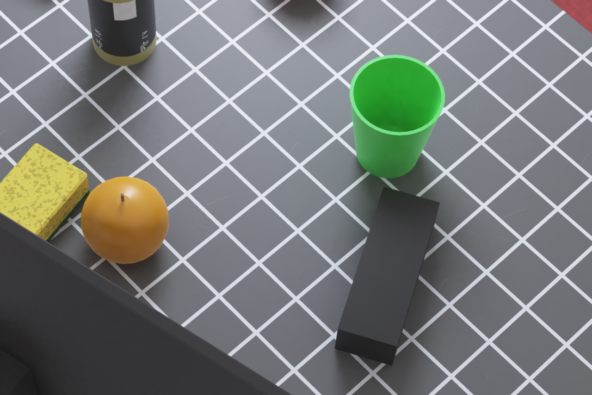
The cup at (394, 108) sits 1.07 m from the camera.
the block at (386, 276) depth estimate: 1 m
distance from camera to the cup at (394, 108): 1.07 m
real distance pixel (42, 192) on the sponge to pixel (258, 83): 0.18 m
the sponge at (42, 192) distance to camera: 1.02 m
